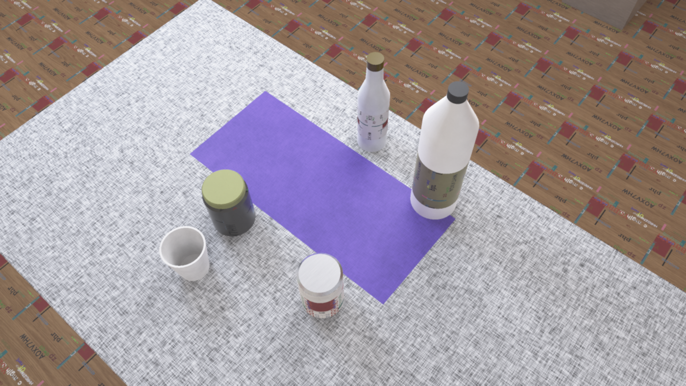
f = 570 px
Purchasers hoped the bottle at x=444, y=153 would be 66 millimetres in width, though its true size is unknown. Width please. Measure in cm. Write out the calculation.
Distance ≈ 91.2 cm
Endpoints: (418, 142), (470, 157)
Apparent size = √((470 − 418)² + (157 − 142)²) = 54 px
True size = distance × apparent size ÷ focal length = 91.2 × 54 ÷ 570 = 8.6 cm
